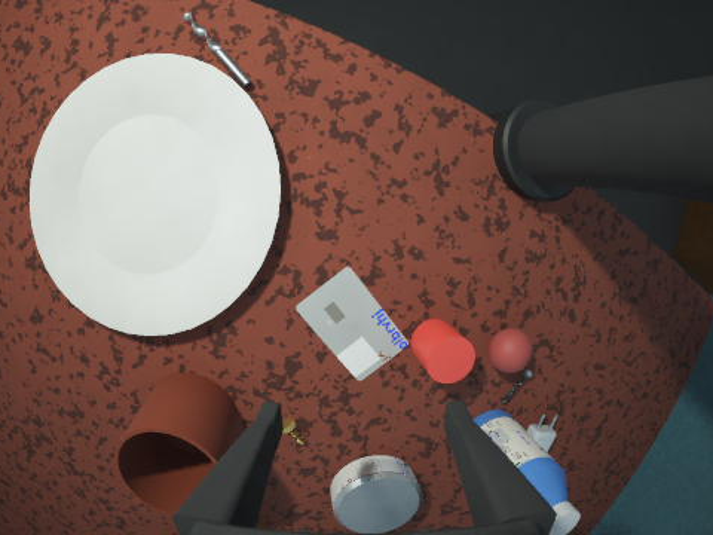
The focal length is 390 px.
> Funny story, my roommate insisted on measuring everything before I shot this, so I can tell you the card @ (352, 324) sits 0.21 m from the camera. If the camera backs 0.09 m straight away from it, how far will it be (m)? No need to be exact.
0.3 m
